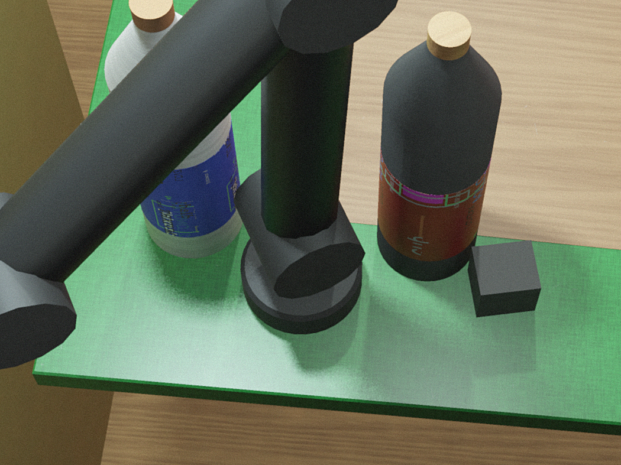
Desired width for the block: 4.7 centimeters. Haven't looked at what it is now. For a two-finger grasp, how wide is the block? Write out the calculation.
Distance ≈ 116.1 cm
Edges: (470, 282), (538, 274)
Size in the image = √((538 - 470)² + (282 - 274)²) = 68 px
Focal length ≈ 1370 px
True size = distance · size in the image / focal length = 116.1 · 68 / 1370 = 5.8 cm
